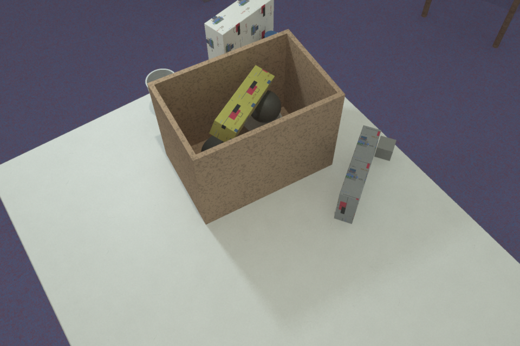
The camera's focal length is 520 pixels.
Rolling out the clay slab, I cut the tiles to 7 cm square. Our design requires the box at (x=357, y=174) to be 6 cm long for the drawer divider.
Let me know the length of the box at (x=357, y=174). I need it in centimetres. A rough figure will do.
20 cm.
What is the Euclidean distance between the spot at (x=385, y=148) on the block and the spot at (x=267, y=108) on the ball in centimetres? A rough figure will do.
27 cm.
